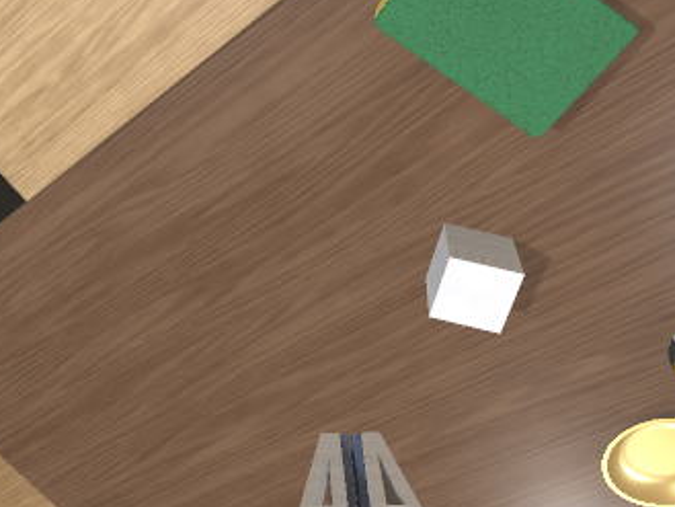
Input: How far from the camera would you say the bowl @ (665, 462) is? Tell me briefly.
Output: 20.1 inches from the camera.
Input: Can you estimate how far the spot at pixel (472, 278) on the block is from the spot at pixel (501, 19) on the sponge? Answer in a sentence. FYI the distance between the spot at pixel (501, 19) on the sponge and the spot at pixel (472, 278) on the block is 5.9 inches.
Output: I get 5.9 inches.
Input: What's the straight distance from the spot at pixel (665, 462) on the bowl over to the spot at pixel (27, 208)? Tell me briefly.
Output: 19.6 inches
